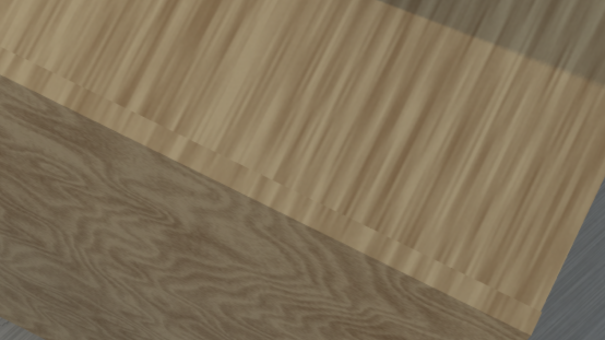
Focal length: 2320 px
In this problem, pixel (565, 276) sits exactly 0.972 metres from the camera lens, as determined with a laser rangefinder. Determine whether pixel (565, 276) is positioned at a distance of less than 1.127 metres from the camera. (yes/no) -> Yes.
